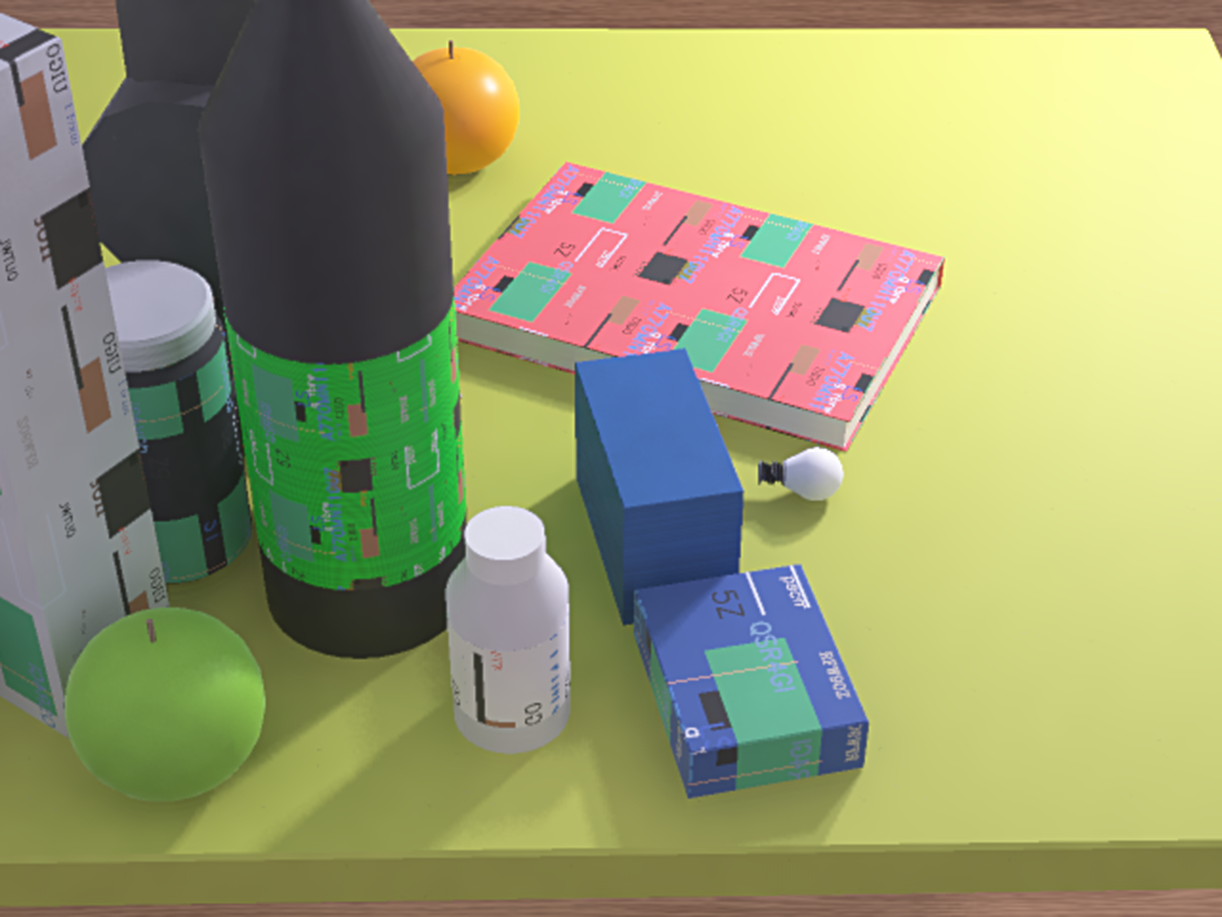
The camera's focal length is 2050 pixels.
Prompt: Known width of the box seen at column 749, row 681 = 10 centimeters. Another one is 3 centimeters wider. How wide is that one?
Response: 13 centimeters.

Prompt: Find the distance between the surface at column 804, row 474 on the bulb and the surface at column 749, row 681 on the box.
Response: 18 centimeters.

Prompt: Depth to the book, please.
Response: 136 centimeters.

